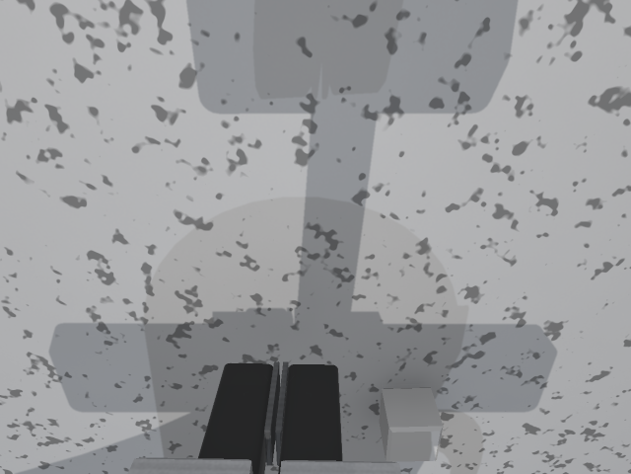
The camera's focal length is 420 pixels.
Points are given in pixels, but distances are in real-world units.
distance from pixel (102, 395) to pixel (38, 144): 104 mm
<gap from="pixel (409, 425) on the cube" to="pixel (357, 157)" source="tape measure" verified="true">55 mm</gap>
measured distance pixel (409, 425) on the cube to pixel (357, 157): 55 mm
